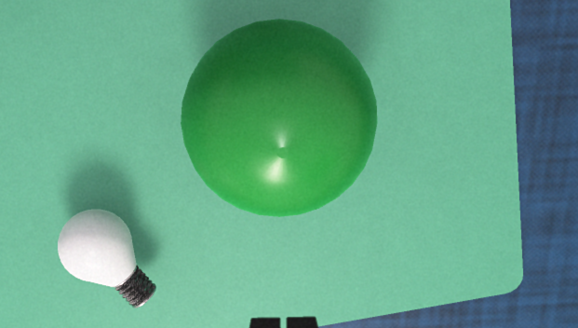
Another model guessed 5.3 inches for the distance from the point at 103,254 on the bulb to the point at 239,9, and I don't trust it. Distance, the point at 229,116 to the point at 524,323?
7.7 inches
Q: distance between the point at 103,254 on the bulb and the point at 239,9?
4.3 inches
